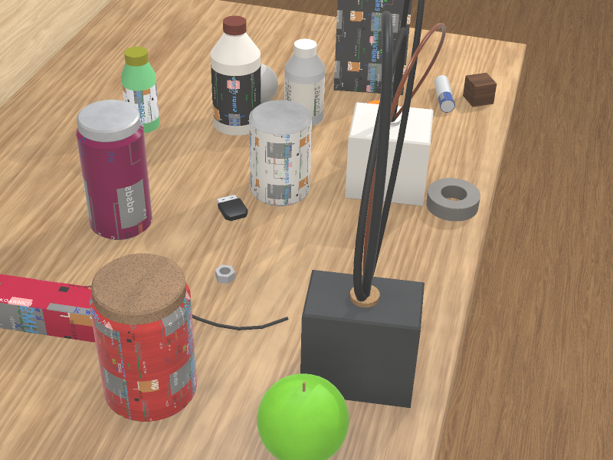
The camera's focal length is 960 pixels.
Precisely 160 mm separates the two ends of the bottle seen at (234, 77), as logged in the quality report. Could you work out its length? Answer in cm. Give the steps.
True size ≈ 16.0 cm (given)
No estimate is needed, so the answer is 16.0 cm.
